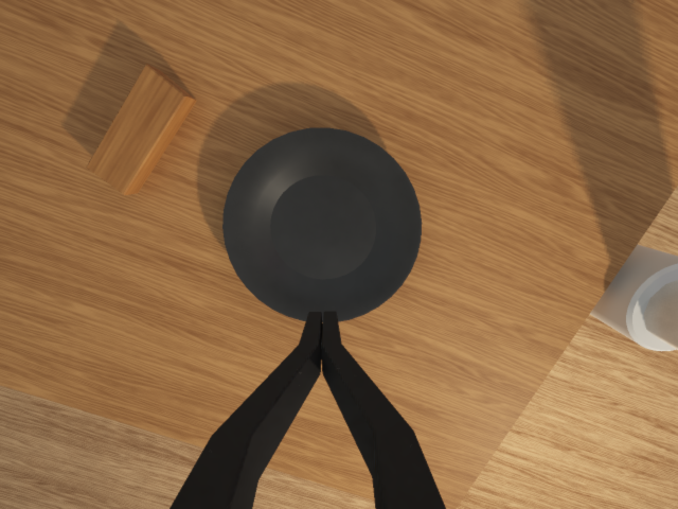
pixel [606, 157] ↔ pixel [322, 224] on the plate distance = 25 cm.
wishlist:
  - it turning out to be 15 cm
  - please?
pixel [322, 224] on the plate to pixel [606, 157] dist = 25 cm.
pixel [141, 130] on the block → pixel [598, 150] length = 38 cm.
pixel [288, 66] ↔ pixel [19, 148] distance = 24 cm.
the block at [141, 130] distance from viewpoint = 25 cm.
